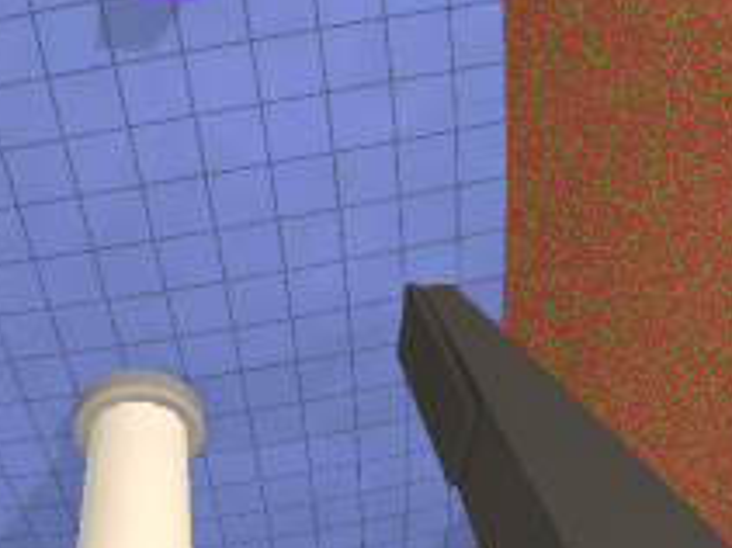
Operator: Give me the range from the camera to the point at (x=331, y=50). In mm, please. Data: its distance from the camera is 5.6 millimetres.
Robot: 5.6 millimetres can't be right. It looks like about 432 millimetres.
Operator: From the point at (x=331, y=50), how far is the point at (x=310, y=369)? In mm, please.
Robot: 224 millimetres
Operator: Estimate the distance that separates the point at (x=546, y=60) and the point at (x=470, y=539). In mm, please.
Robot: 742 millimetres
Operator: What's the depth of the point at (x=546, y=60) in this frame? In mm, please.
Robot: 1177 millimetres
